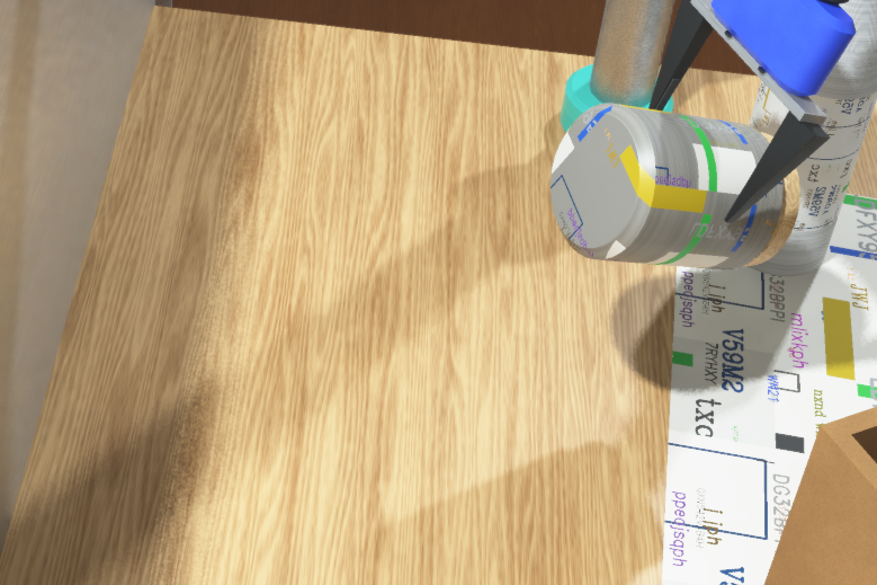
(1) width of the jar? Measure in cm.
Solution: Just about 8.3 cm.
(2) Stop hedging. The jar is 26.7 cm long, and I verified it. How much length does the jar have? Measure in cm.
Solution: 26.7 cm.
